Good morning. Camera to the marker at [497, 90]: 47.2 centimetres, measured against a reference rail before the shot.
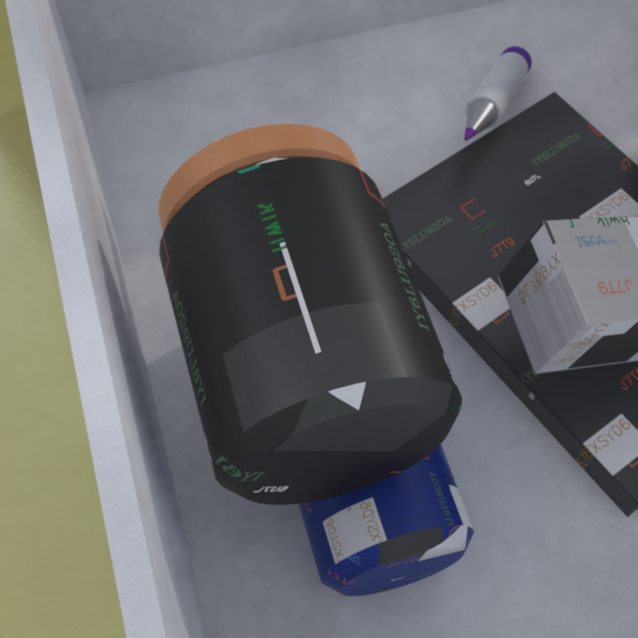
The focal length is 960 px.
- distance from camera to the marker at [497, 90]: 47.2 centimetres.
